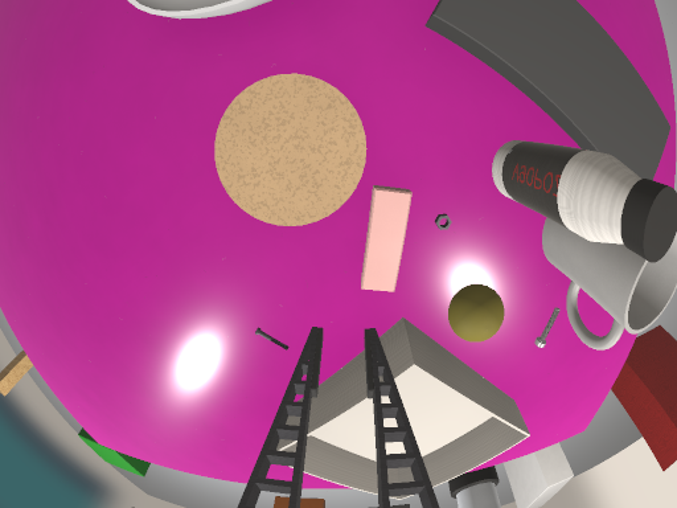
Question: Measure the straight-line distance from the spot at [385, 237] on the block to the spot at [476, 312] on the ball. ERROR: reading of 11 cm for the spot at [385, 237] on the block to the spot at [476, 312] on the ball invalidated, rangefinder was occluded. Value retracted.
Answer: 7.9 cm

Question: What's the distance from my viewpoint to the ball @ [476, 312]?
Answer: 17.4 cm

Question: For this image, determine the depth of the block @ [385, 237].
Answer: 18.3 cm

